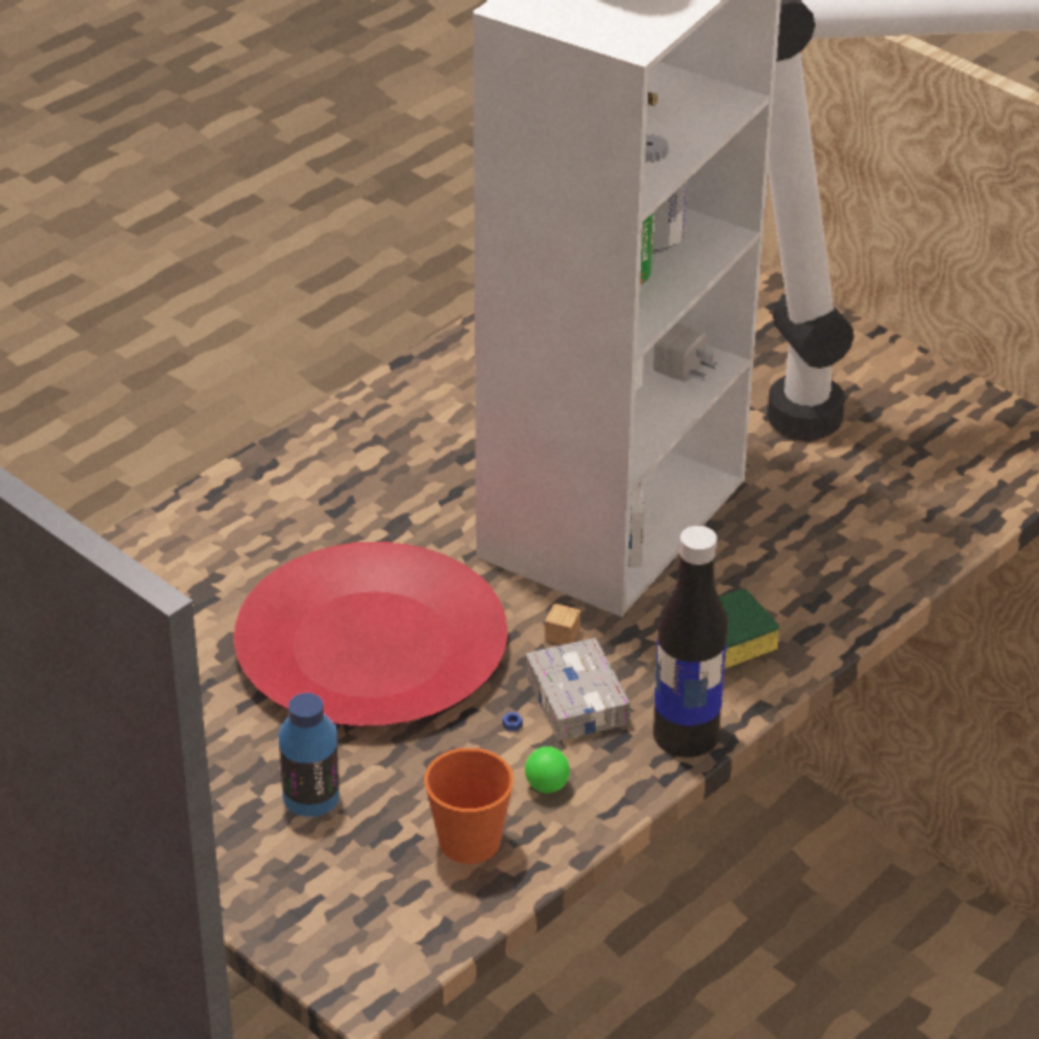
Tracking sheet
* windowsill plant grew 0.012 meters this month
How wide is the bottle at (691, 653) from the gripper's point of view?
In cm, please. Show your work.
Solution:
Distance from the camera ≈ 236.2 cm
Edges: (659, 640), (724, 644)
Size in the image = sqrt((724 - 659)^2 + (644 - 640)^2) = 65 px
Focal length ≈ 2740 px
True size = distance from the camera * size in the image / focal length = 236.2 * 65 / 2740 = 5.6 cm
